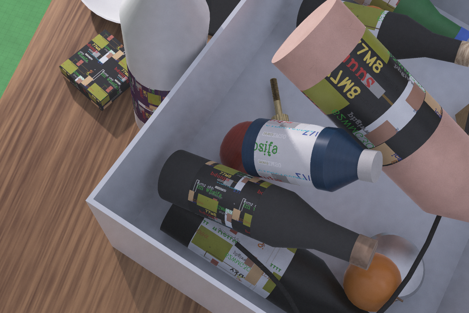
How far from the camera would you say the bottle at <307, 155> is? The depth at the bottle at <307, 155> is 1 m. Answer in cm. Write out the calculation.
Distance from the camera ≈ 100.0 cm, as given
No estimate is needed, so the answer is 100.0 cm.
